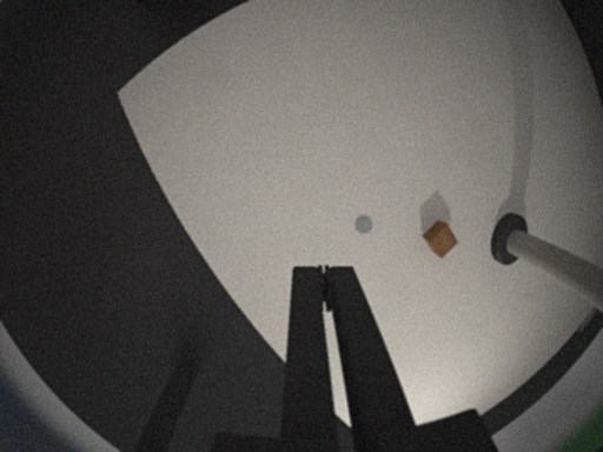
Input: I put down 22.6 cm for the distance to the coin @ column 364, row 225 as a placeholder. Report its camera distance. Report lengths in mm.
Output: Depth: 303 millimeters.
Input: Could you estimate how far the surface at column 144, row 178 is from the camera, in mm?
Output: 903 millimeters from the camera.
